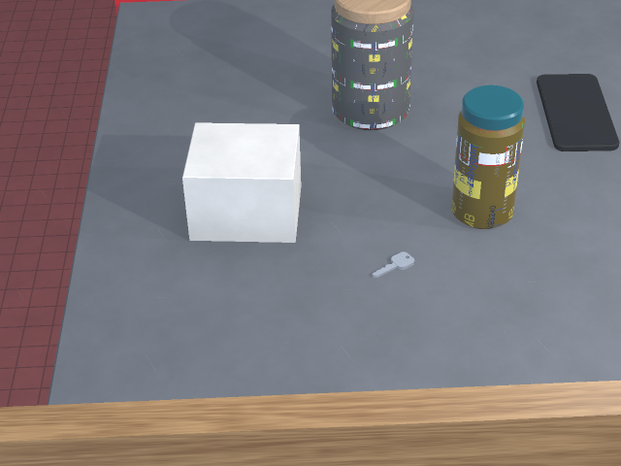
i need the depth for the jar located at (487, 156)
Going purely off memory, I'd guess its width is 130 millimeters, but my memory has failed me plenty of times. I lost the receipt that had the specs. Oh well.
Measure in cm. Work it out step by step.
True size ≈ 6.0 cm
Endpoints: (455, 154), (519, 159)
Size in the image = sqrt((519 - 455)^2 + (159 - 154)^2) = 64 px
Focal length ≈ 1140 px
Depth = focal length * true size / size in the image = 1140 * 6.0 / 64 = 106.9 cm
